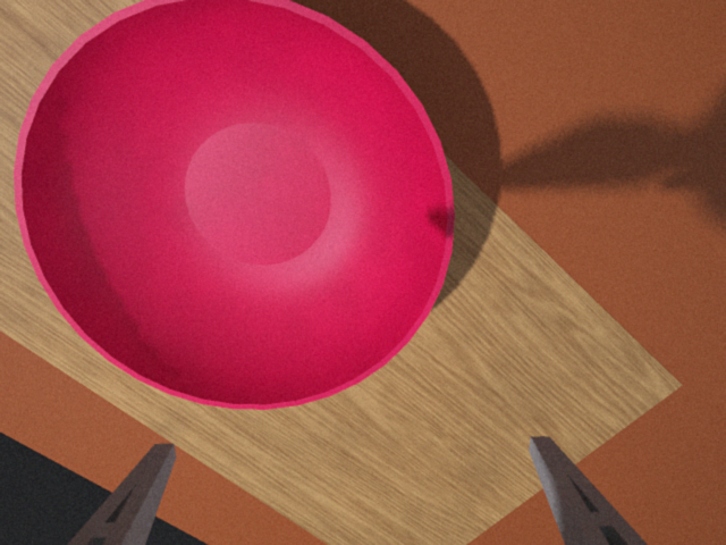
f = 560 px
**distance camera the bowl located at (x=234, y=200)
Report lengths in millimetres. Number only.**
283

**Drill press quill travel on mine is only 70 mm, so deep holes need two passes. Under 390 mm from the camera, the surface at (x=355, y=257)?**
yes

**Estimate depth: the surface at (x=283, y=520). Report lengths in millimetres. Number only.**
374

